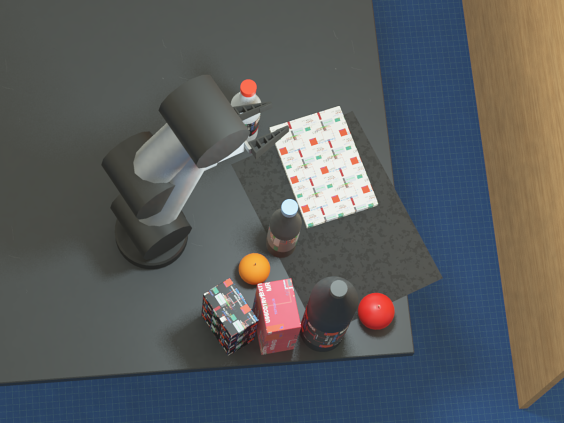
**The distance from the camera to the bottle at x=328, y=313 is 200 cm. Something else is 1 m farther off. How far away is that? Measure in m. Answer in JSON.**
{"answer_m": 3}

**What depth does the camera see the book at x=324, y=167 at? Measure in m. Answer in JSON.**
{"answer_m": 2.25}

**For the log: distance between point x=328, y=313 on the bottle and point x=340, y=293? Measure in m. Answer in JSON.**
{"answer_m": 0.05}

